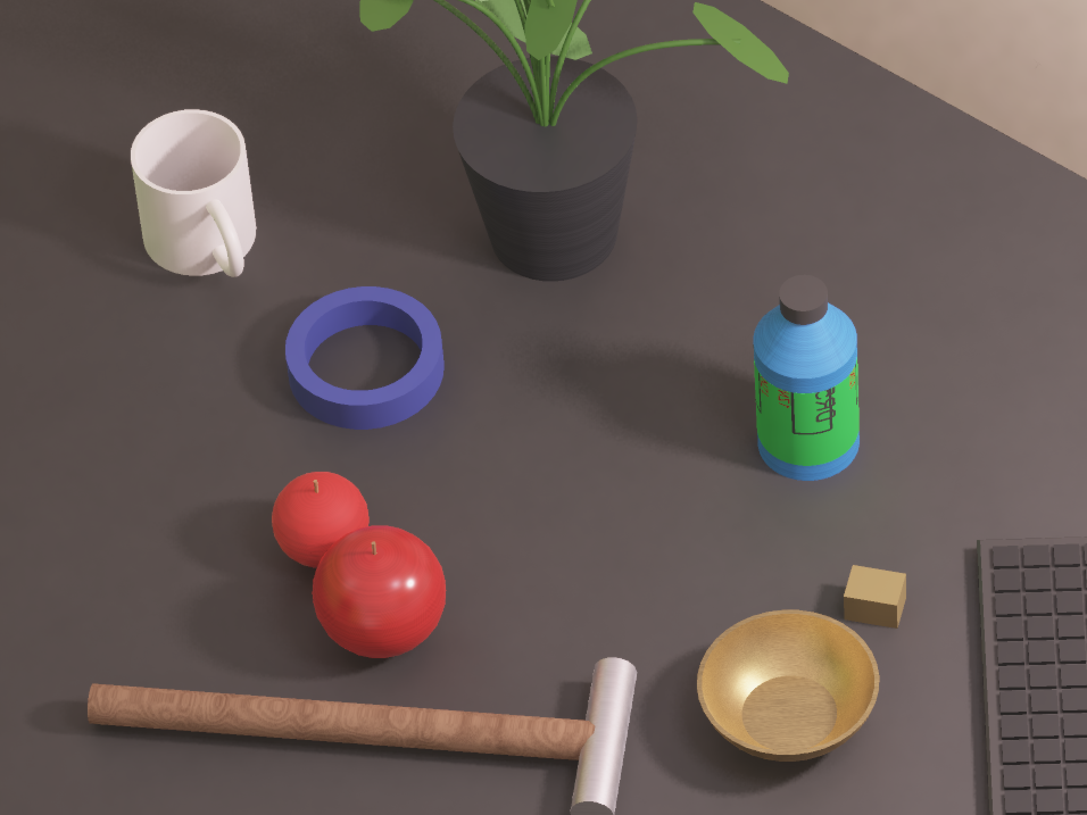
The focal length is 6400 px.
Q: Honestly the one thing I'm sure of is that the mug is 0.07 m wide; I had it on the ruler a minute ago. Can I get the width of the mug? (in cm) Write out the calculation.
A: Physical size ≈ 7.0 cm (as stated)
There's nothing to calculate: the width is 7.0 cm.
